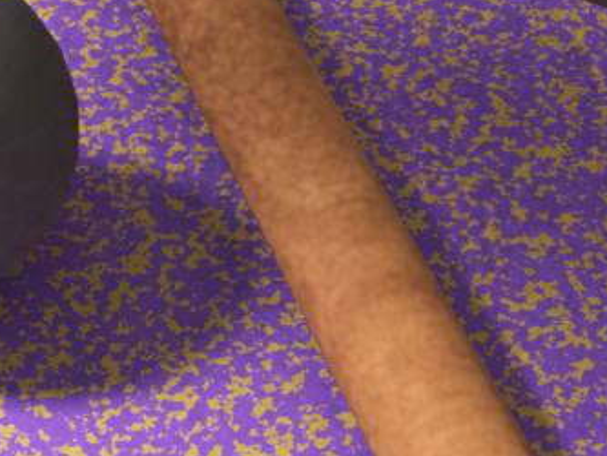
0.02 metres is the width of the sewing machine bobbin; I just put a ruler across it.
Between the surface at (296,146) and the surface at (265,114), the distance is 0.012 metres.
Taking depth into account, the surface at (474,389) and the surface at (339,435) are 0.034 metres apart.
